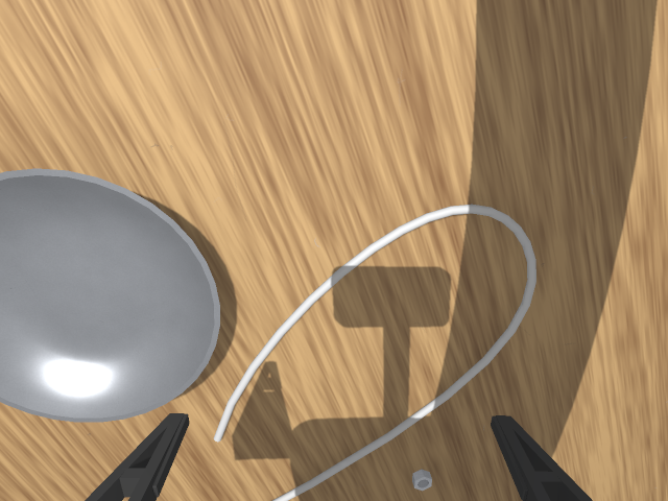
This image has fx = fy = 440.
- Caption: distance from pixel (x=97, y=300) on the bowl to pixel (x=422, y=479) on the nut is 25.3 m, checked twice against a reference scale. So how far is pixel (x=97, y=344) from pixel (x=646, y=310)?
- 34.5 centimetres.
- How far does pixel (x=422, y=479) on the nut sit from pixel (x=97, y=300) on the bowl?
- Roughly 25.3 centimetres. The 25.3 m figure must have the wrong number or unit.
